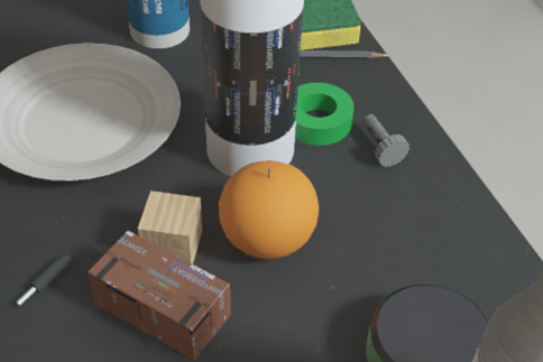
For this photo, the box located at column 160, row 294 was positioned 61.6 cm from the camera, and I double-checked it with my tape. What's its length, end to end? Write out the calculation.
Distance from the camera = 61.6 cm (your figure)
Opposite edges: (101, 259), (220, 327)
Span in pixels = sqrt((220 - 101)^2 + (327 - 259)^2) = 137 px
Focal length: about 850 px
True span = distance from the camera * span in pixels / focal length = 61.6 * 137 / 850 = 9.9 cm
